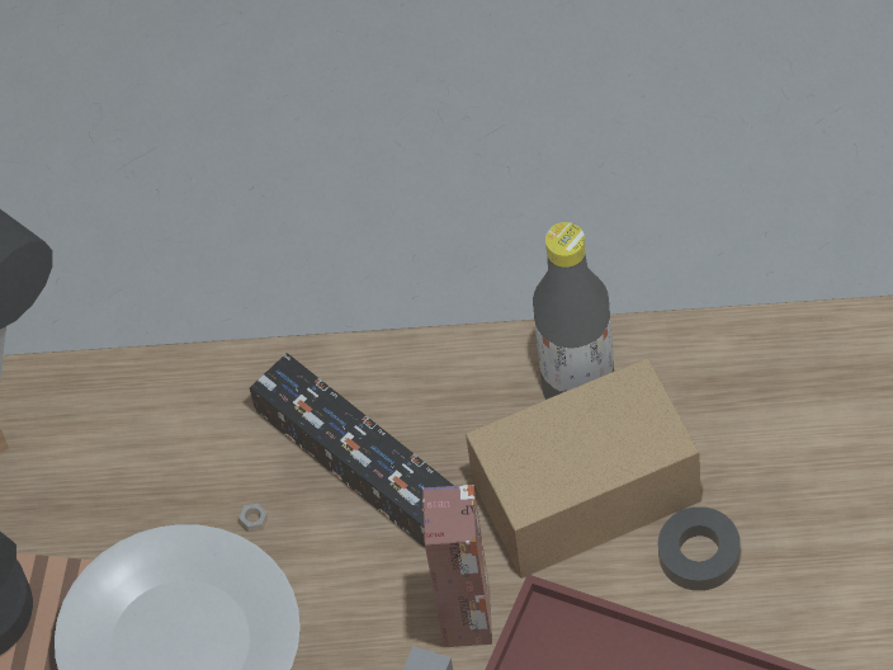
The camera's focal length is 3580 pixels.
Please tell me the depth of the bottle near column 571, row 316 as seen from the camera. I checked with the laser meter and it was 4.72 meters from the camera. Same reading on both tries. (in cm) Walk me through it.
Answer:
Distance from the camera = 472.0 cm (your figure)
Answer: 472.0 cm
